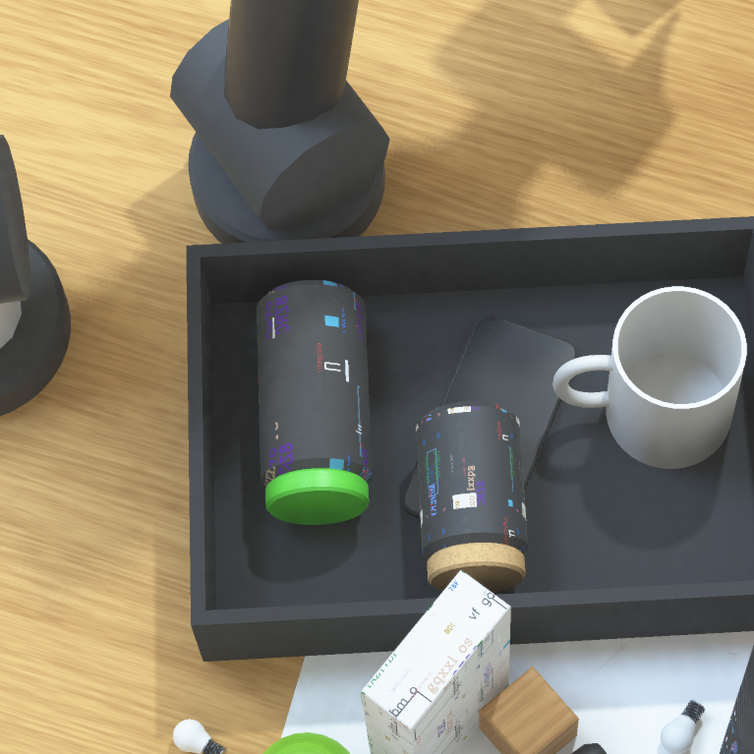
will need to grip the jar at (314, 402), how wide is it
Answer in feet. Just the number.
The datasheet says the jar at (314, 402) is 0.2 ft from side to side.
0.2
